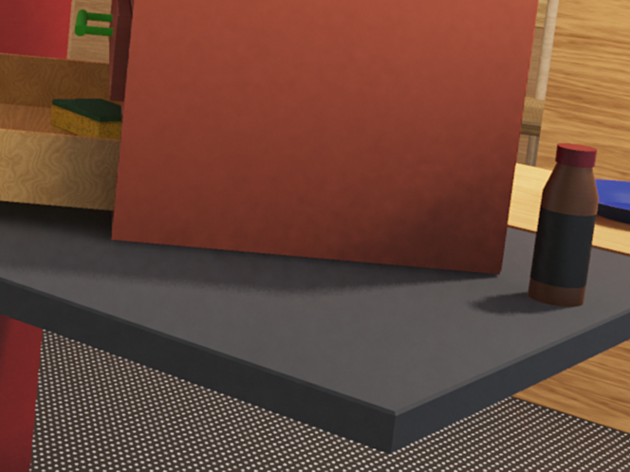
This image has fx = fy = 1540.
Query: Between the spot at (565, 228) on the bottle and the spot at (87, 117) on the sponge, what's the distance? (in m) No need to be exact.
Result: 0.53 m
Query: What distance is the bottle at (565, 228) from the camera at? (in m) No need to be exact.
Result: 1.18 m
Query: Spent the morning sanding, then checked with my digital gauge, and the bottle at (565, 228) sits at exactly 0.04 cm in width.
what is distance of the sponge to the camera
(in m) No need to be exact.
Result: 1.55 m
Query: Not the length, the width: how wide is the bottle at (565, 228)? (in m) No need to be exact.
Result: Roughly 0.04 m. The 0.04 cm figure must have the wrong number or unit.
